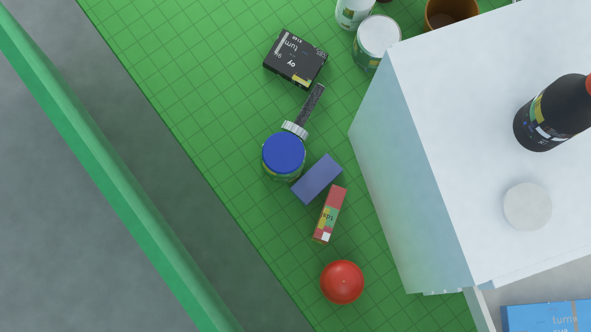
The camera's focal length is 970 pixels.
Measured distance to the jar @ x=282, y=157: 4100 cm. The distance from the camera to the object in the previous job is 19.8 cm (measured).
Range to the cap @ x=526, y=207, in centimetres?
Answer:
about 110.6 cm
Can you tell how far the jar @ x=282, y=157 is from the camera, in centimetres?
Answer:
That 4100 cm doesn't fit this picture. I'd estimate 156.3 cm.
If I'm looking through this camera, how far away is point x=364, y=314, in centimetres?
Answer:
about 163.6 cm
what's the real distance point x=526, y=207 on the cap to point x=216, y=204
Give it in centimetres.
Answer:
about 128.6 cm
